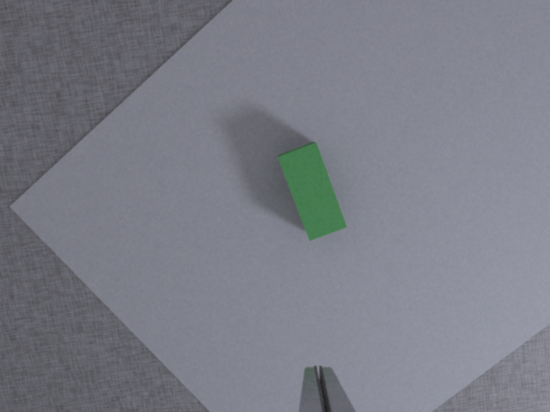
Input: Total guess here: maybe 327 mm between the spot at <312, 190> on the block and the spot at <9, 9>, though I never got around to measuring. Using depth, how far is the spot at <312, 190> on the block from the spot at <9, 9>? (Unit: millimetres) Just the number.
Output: 268
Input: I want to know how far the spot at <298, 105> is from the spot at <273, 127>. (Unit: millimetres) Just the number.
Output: 26
